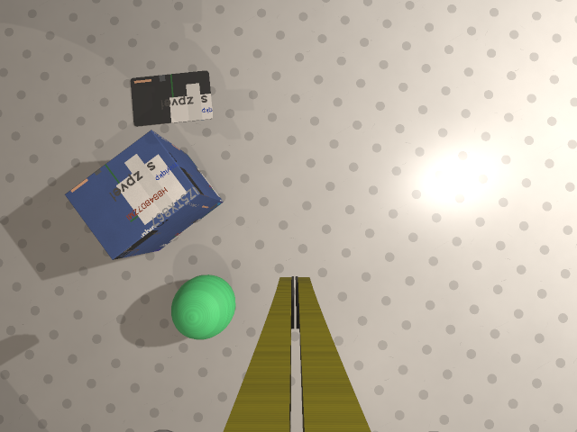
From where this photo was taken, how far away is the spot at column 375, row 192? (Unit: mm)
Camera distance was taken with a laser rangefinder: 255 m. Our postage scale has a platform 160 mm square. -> 255 m can't be right. It looks like about 255 mm.
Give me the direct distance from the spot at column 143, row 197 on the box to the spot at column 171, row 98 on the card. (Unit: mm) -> 135 mm
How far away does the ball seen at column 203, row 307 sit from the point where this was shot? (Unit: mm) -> 198 mm
